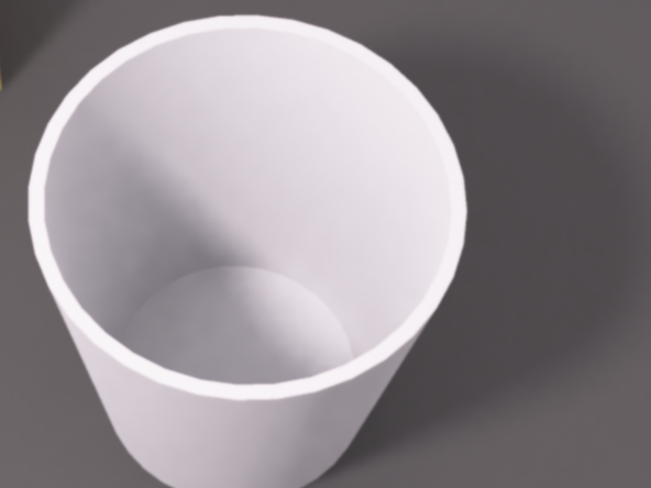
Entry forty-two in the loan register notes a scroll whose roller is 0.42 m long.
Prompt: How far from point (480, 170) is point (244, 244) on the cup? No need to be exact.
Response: 0.07 m

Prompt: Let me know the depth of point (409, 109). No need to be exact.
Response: 0.49 m

